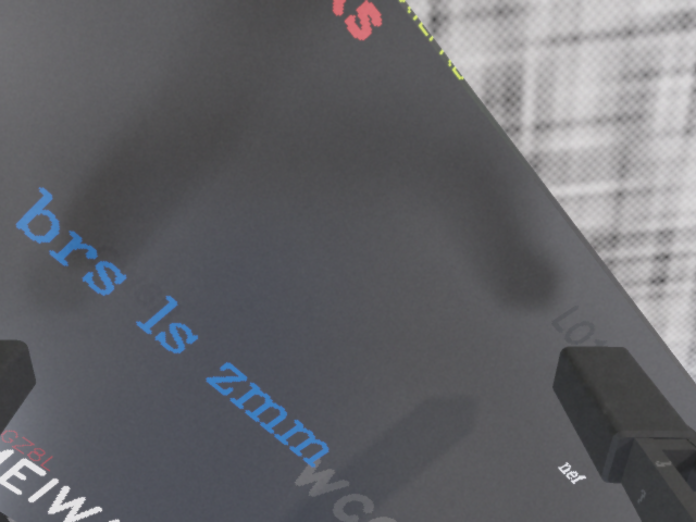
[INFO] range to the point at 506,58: 126 mm
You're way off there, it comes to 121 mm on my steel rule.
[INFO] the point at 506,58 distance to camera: 121 mm
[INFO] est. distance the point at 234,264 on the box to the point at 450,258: 31 mm
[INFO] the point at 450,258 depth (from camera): 87 mm
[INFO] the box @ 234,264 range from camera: 85 mm
